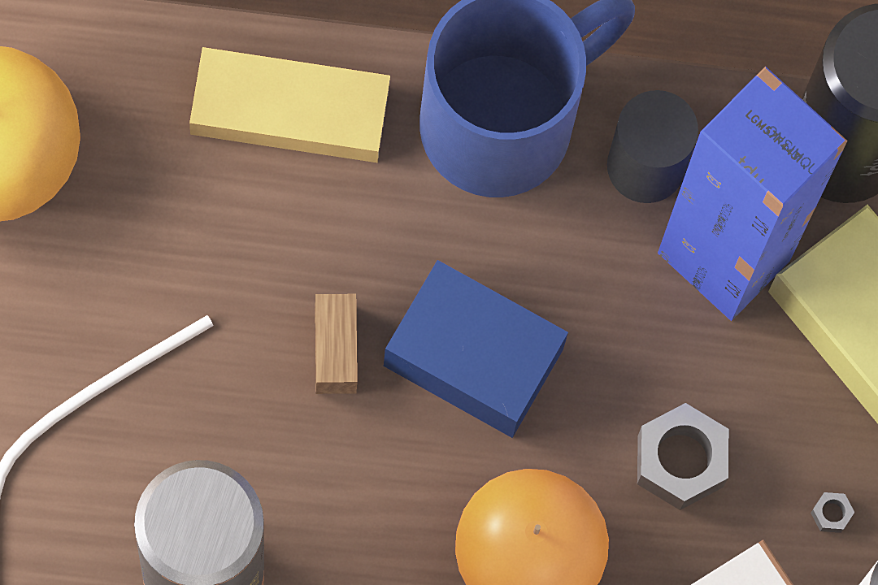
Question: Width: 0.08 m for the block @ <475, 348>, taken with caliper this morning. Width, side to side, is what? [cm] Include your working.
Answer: Actual size ~ 8.0 cm (from the question)
No estimate is needed, so the answer is 8.0 cm.
